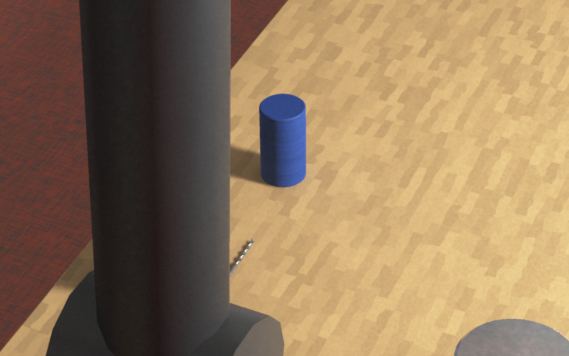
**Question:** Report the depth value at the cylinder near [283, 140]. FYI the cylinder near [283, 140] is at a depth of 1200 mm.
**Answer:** 1200 mm

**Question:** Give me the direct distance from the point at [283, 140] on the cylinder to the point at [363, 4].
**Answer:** About 291 mm

